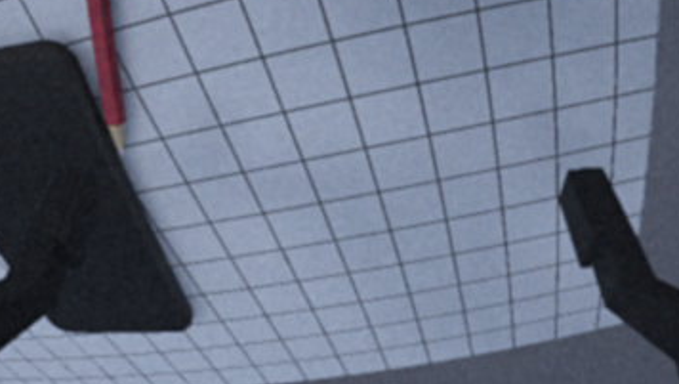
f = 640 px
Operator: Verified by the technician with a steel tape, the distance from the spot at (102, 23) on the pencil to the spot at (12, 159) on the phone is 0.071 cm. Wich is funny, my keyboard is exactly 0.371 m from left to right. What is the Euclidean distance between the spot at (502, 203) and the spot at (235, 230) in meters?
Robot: 0.103 m
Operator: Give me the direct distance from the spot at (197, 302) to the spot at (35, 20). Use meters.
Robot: 0.149 m
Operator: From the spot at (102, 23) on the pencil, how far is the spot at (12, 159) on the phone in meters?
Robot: 0.071 cm can't be right. It looks like about 0.071 m.
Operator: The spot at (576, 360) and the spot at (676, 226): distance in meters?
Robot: 0.764 m
